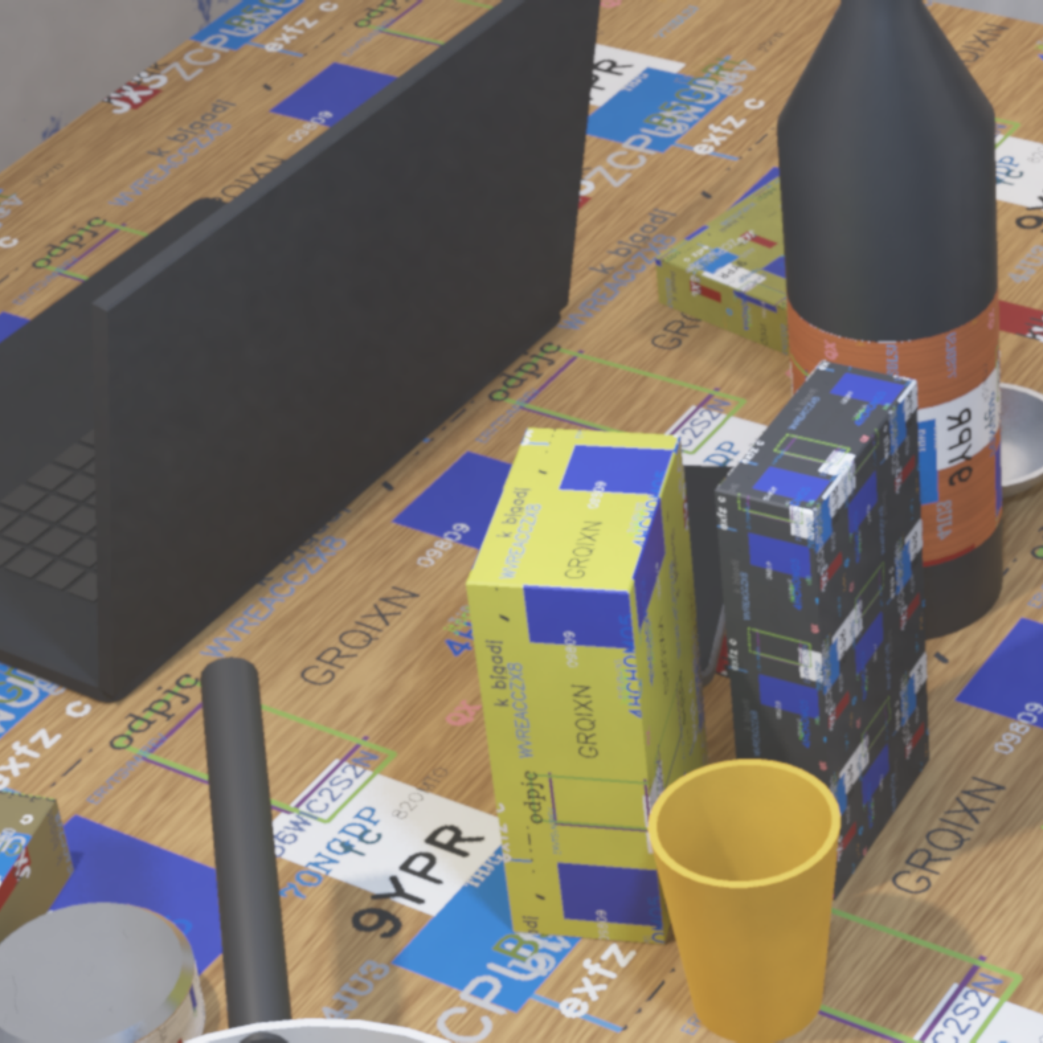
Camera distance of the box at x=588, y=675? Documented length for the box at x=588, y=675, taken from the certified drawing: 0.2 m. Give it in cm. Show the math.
Physical size ~ 20.0 cm (your figure)
Edge pixels: (566, 430), (610, 939)
Size in pixels = sqrt((610 - 566)**2 + (939 - 430)**2) = 511 px
Focal length ~ 3300 px
Depth = focal length * physical size / size in pixels = 3300 * 20.0 / 511 = 129.2 cm
